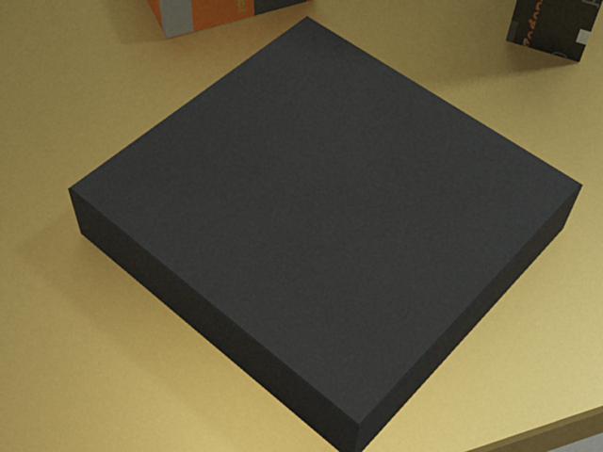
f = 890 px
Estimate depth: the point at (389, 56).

46.4 cm.

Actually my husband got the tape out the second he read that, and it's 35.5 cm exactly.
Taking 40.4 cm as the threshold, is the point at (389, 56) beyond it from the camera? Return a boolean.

False

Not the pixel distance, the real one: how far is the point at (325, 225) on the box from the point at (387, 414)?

6 cm.

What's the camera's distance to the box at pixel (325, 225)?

27.3 cm.

